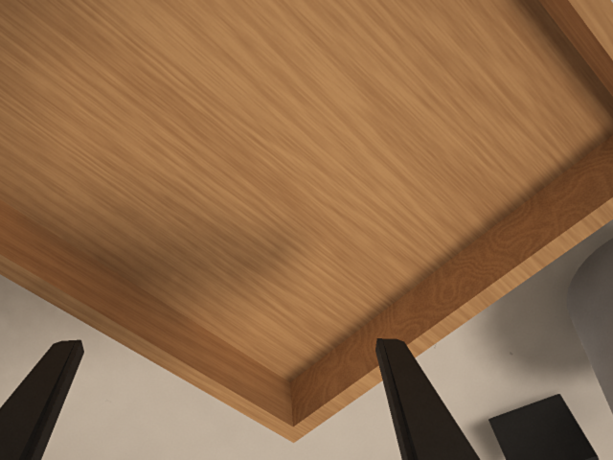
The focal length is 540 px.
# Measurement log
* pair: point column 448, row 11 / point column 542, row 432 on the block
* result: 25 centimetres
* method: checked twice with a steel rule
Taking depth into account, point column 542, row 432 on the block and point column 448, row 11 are 25 centimetres apart.
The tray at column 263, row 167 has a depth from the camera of 24.2 centimetres.
